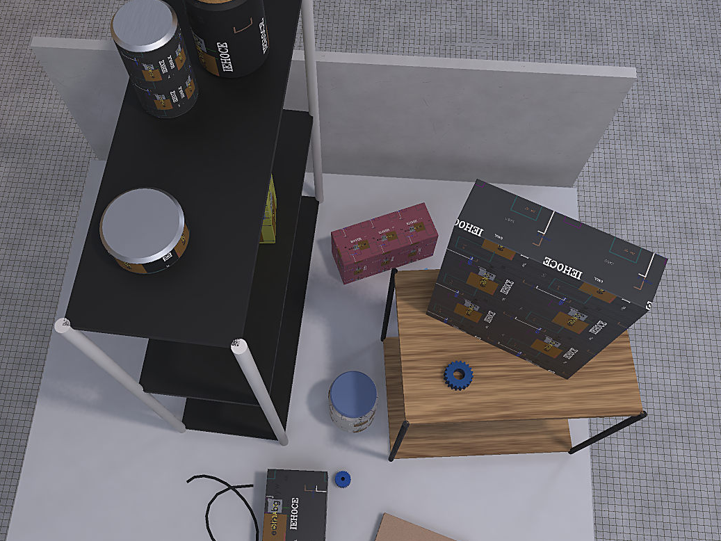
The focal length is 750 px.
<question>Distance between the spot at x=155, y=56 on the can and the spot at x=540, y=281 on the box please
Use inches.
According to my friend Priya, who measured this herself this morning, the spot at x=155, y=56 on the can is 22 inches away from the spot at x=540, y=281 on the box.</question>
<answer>22 inches</answer>
